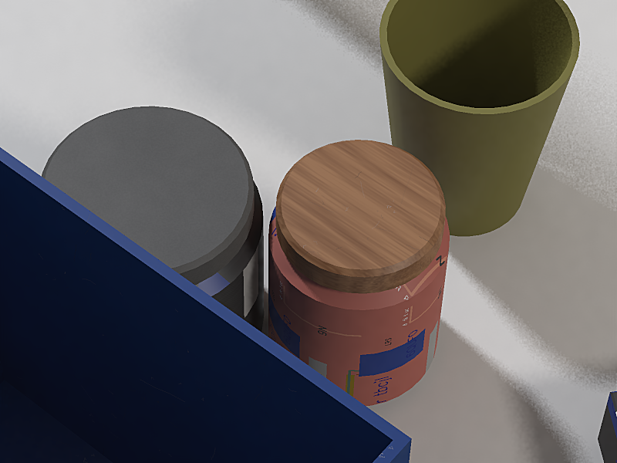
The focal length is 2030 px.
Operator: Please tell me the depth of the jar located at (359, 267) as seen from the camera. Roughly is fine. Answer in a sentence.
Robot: I'd say 30 inches.
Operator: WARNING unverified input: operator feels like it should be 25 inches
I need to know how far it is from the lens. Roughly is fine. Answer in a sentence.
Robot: The camera is 30 inches from the jar located at (359, 267).
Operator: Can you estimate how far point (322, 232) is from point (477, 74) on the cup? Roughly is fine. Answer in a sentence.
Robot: They're about 6 inches apart.
